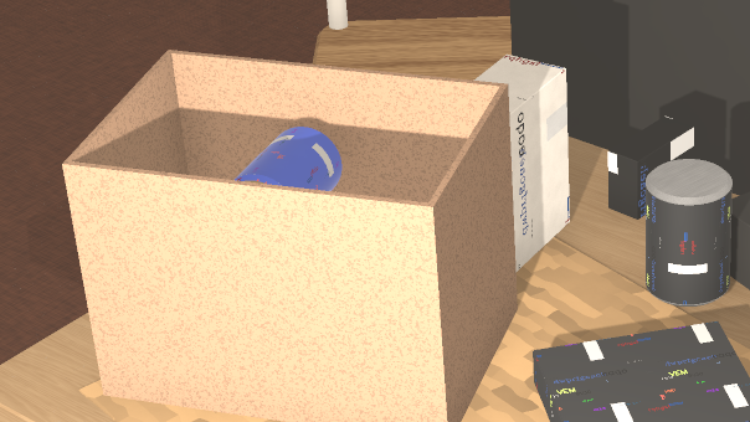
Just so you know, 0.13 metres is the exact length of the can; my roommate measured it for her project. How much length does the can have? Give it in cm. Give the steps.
True size = 13.0 cm, as given
There's nothing to calculate: the length is 13.0 cm.
